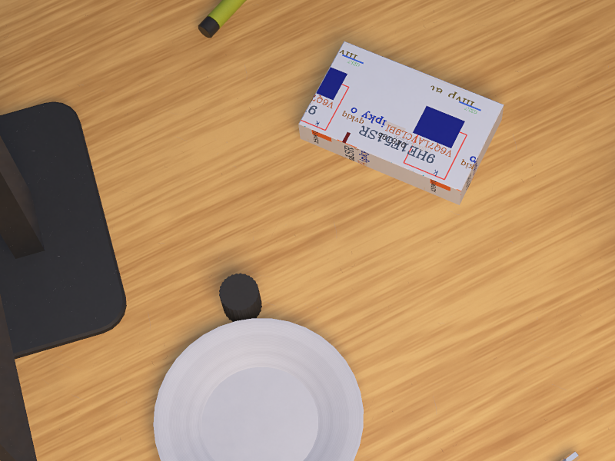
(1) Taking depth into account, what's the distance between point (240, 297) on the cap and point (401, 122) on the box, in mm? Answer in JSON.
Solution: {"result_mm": 204}
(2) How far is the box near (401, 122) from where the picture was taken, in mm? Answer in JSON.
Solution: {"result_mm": 1230}
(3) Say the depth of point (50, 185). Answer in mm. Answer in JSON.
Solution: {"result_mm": 1246}
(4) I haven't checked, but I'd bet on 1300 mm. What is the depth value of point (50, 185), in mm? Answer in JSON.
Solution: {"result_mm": 1246}
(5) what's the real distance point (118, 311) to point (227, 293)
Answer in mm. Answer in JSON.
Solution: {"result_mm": 94}
